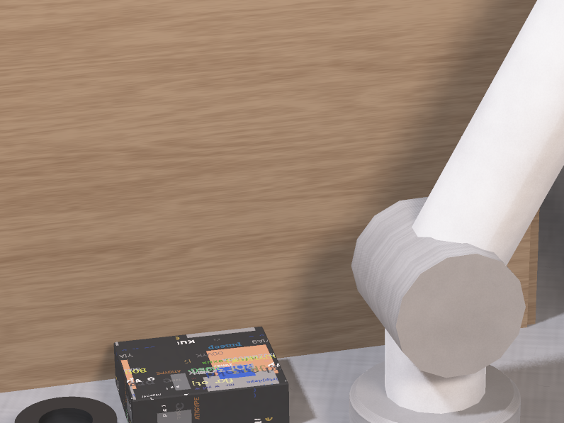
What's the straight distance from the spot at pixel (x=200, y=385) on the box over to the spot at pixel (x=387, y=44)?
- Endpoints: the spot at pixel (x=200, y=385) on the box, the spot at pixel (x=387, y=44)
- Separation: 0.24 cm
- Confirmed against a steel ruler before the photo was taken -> Roughly 0.24 m. The 0.24 cm figure must have the wrong number or unit.
